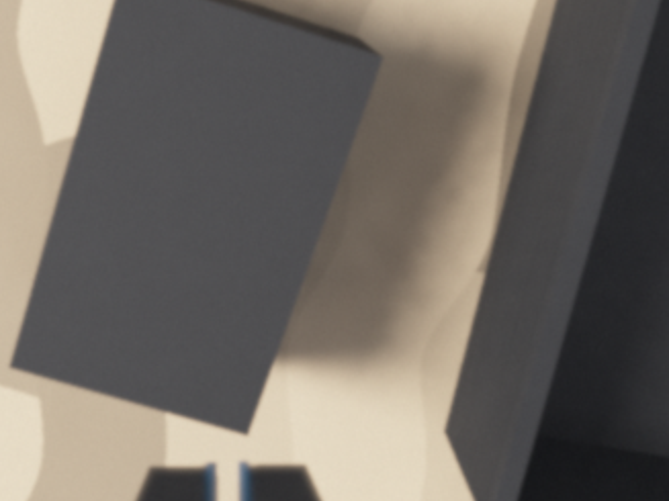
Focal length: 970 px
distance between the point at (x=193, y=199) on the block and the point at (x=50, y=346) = 4.9cm.
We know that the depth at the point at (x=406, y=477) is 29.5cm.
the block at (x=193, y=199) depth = 21.8cm.
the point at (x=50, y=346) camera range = 22.5cm.
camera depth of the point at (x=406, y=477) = 29.5cm.
